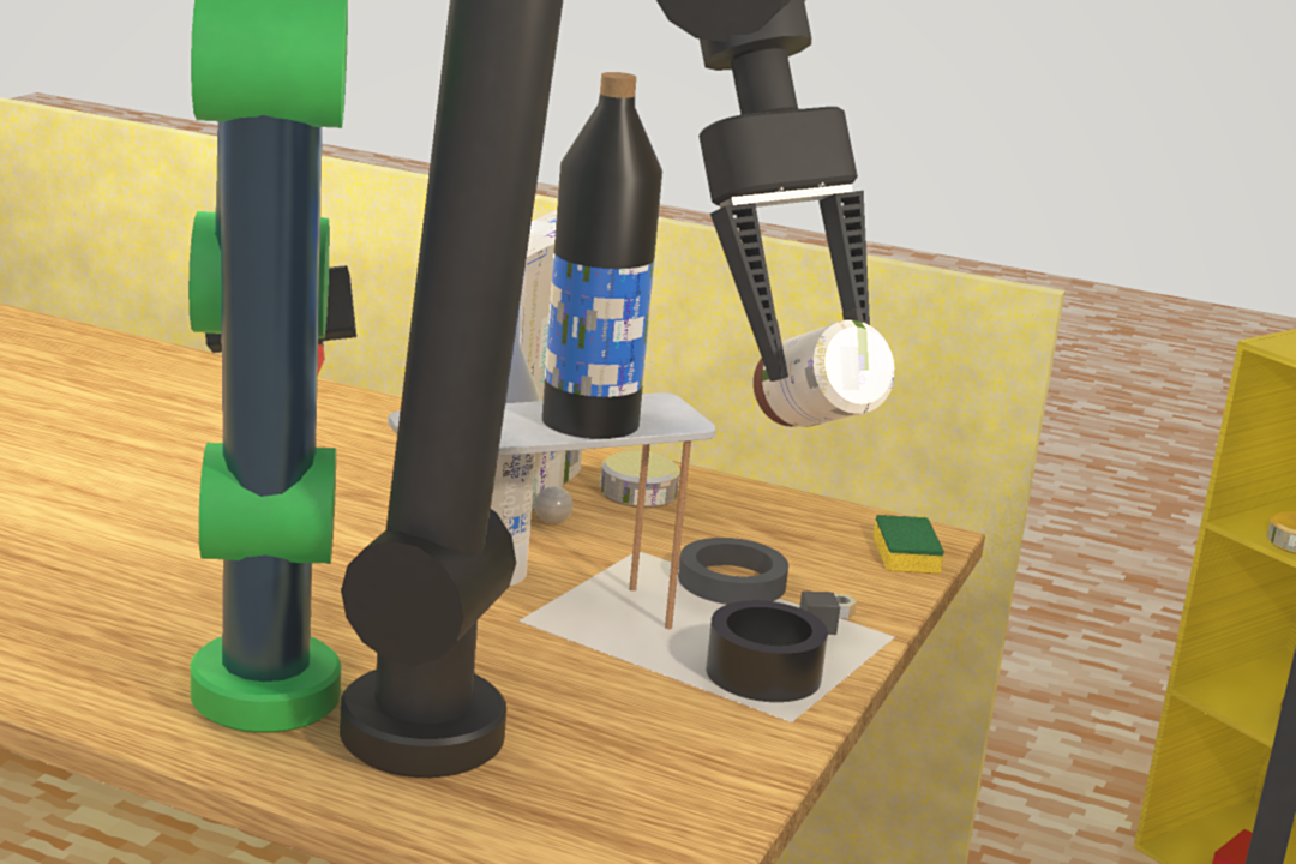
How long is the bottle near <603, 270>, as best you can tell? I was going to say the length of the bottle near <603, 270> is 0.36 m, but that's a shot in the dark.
0.32 m
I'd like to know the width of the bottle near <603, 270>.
0.09 m
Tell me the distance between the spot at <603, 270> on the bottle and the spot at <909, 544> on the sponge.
0.52 m
